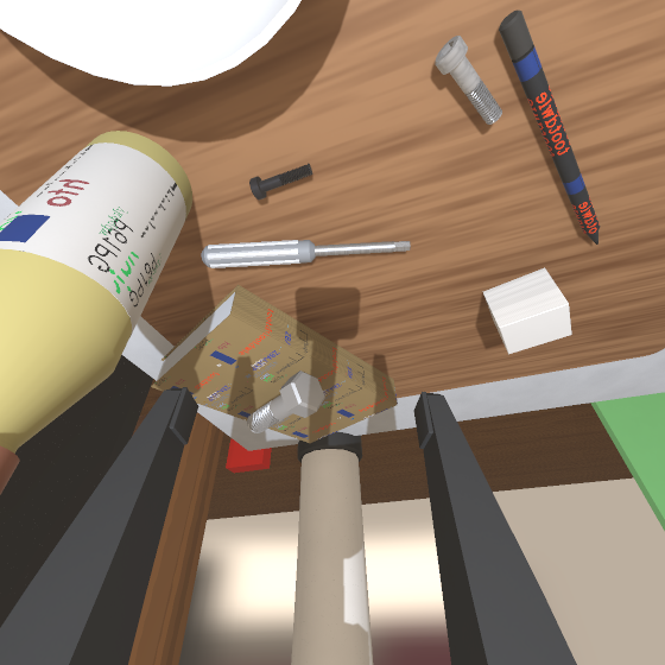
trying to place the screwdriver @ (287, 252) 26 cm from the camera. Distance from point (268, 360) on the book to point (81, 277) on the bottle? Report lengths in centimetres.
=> 16.4 cm
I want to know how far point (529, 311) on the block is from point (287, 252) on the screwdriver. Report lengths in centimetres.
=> 16.4 cm
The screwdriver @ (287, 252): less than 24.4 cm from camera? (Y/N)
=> Y
